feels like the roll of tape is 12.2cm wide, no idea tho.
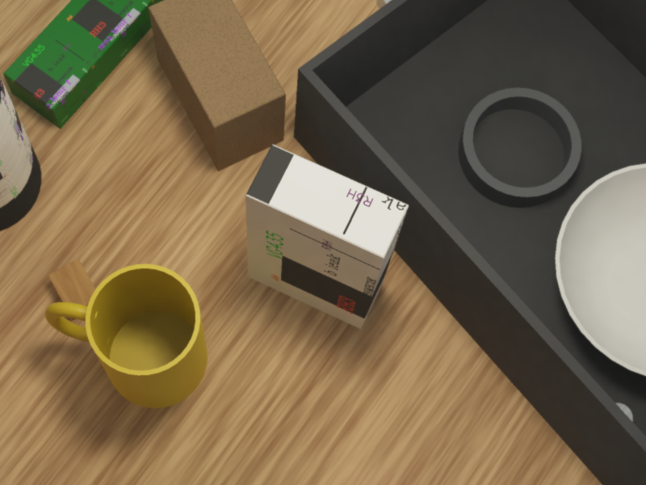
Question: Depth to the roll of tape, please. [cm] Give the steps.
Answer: Real size ≈ 9.0 cm
Opposite edges: (464, 125), (574, 170)
Size in pixels = √((574 − 464)² + (170 − 125)²) = 119 px
Focal length ≈ 1210 px
Distance = focal length × real size ÷ size in pixels = 1210 × 9.0 ÷ 119 = 91.5 cm
